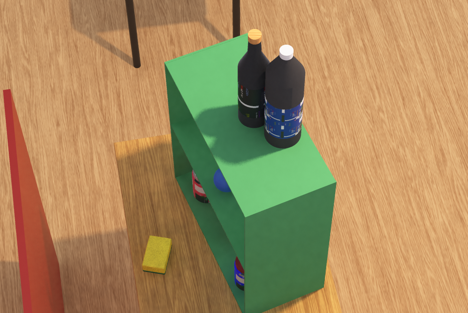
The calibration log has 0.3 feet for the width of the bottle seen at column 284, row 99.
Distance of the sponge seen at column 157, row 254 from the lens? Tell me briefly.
Depth: 11 feet.
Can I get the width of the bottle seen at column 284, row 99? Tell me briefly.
The answer is 0.3 feet.
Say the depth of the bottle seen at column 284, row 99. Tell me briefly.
Depth: 9 feet.
